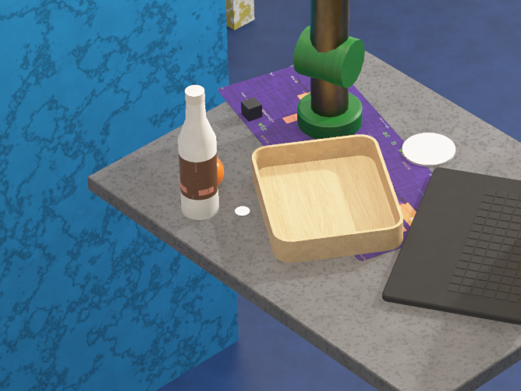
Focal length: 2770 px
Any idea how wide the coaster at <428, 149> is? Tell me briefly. I'd say 9 cm.
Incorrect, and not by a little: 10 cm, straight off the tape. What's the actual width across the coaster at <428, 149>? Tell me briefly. From what you told me, 10 cm.
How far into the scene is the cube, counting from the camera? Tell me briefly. Depth: 538 cm.
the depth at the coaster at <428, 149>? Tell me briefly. 531 cm from the camera.
